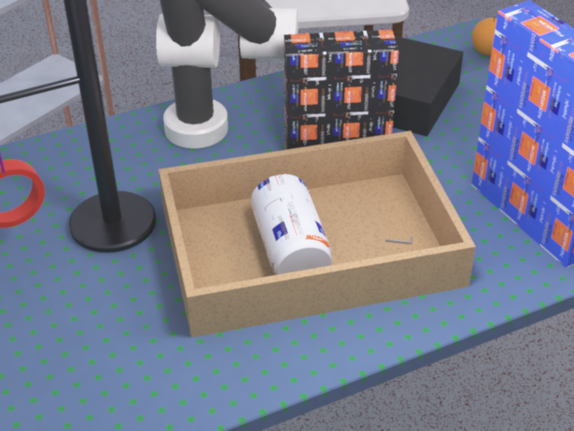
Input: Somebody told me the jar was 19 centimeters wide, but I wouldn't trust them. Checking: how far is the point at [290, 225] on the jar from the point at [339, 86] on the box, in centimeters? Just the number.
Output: 25
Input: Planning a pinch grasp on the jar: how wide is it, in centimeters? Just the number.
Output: 8
